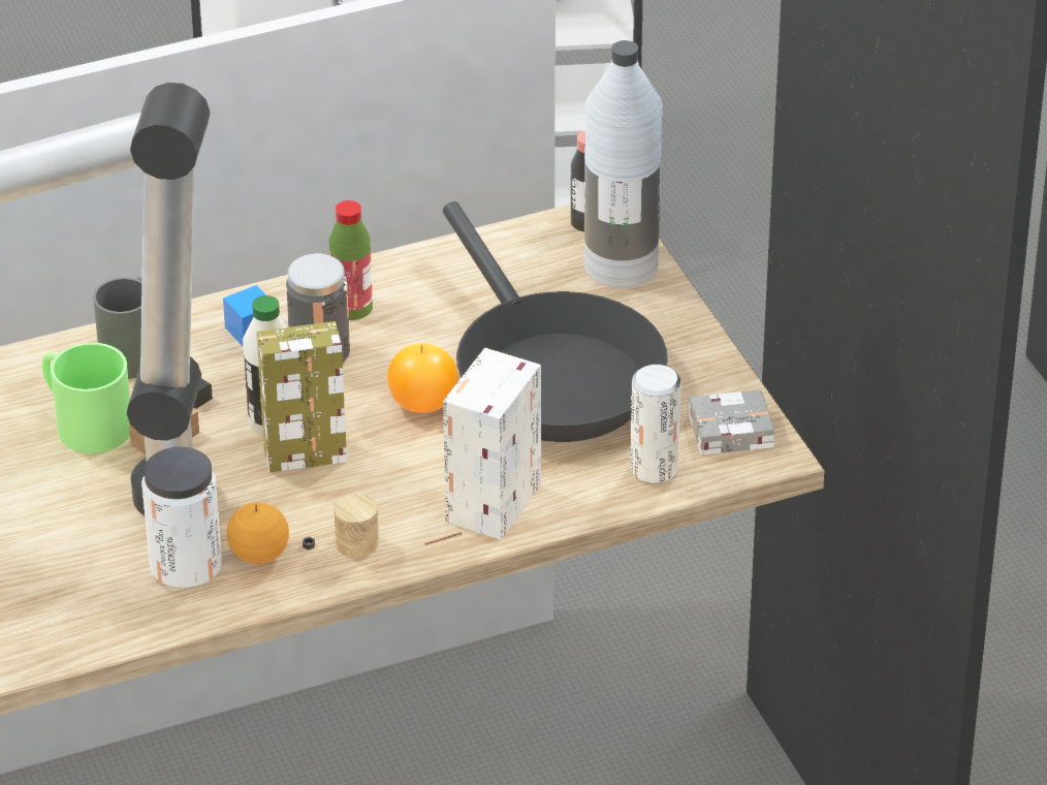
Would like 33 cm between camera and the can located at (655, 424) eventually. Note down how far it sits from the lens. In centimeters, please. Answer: approx. 408 cm
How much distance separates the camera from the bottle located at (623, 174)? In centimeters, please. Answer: approx. 430 cm
